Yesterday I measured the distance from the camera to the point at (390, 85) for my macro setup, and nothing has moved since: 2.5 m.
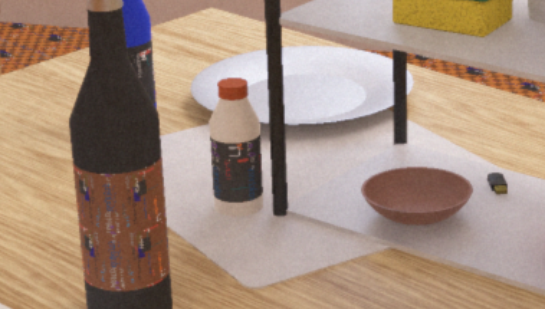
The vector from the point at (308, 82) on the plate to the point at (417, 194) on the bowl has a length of 0.5 m.
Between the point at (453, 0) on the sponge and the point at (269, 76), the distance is 0.27 m.
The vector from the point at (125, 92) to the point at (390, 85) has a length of 0.84 m.
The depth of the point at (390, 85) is 2.5 m.
